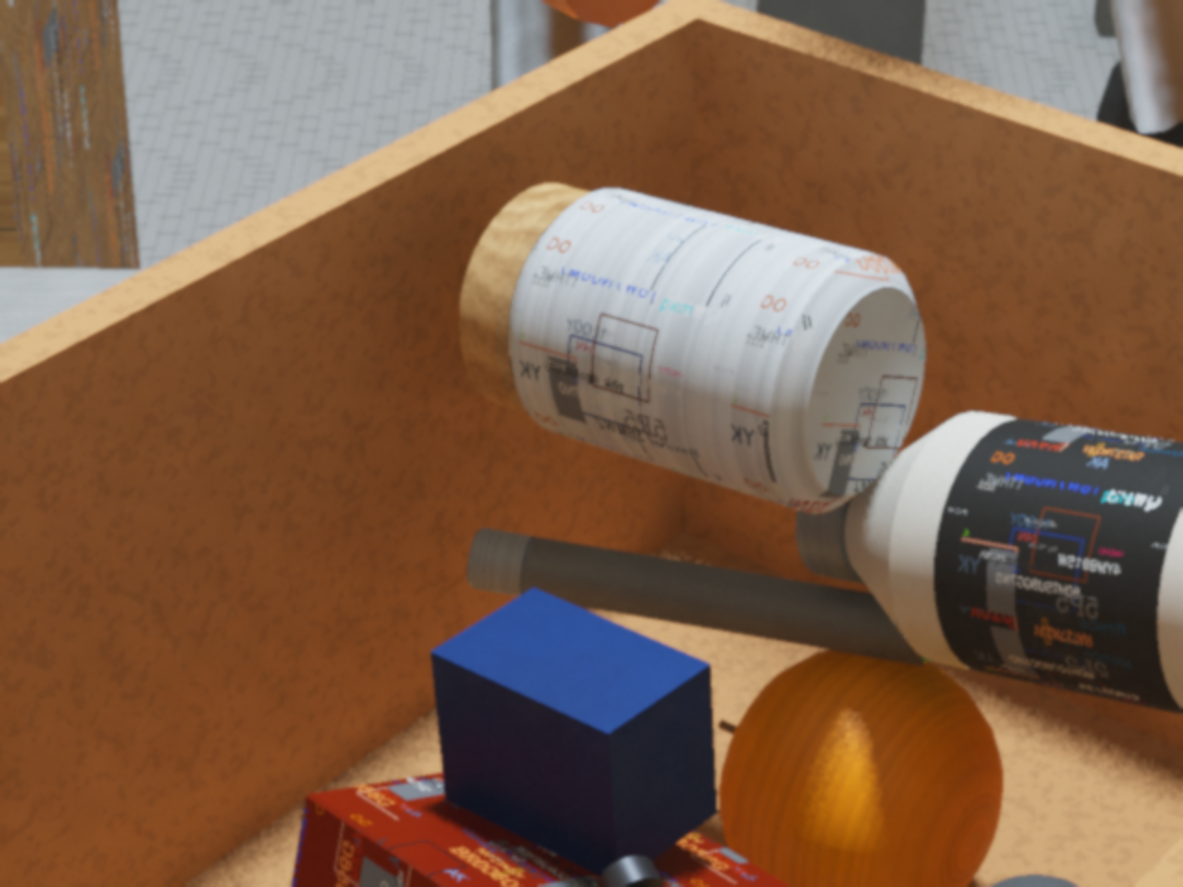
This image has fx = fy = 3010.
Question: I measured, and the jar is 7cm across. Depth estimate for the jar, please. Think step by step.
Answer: Actual size ≈ 7.0 cm (from the question)
Edge pixels: (652, 462), (729, 218)
Size in the image = √((729 - 652)² + (462 - 218)²) = 256 px
Distance = focal length × actual size / size in the image = 3010 × 7.0 / 256 = 82.3 cm
